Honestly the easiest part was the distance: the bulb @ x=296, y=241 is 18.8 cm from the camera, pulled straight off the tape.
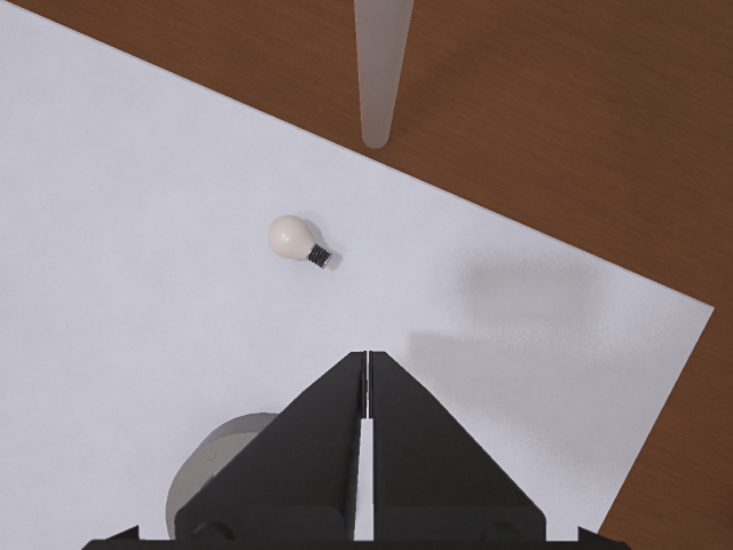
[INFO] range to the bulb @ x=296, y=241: 18.8 cm
